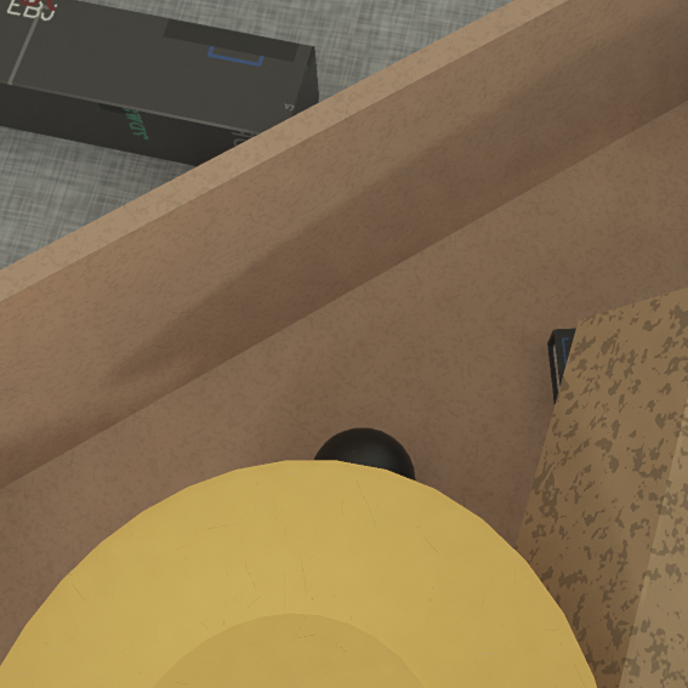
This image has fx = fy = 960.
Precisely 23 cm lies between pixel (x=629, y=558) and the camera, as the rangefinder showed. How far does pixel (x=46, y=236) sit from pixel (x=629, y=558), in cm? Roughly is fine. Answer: 29 cm.
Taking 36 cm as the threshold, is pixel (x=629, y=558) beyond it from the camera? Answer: No.
